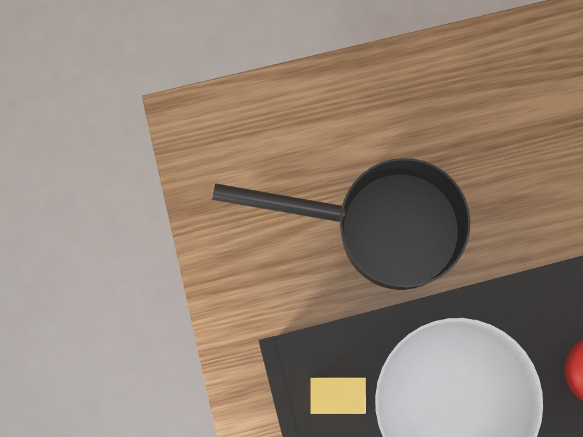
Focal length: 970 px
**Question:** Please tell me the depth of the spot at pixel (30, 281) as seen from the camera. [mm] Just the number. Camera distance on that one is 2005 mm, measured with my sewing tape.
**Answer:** 2005

